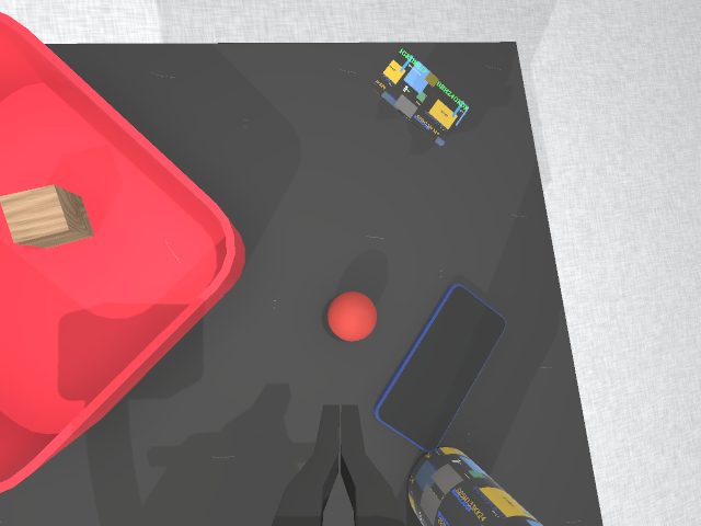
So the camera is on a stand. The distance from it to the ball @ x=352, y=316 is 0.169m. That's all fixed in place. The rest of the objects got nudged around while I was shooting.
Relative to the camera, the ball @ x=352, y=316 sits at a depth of 0.169m.
